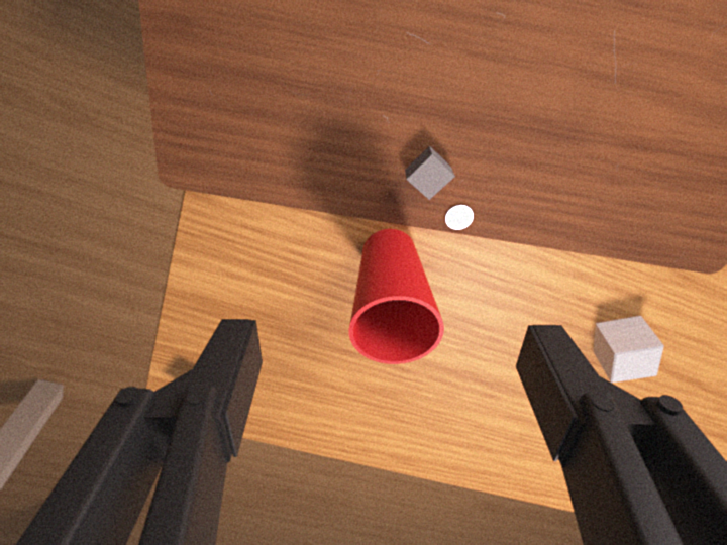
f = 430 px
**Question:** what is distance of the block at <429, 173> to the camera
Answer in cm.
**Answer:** I'd estimate 31.9 centimetres.

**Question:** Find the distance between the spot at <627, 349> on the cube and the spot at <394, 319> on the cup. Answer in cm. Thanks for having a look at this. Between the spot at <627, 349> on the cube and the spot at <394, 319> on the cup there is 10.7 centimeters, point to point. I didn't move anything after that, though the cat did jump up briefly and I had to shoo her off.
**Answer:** I get 10.7 centimetres.

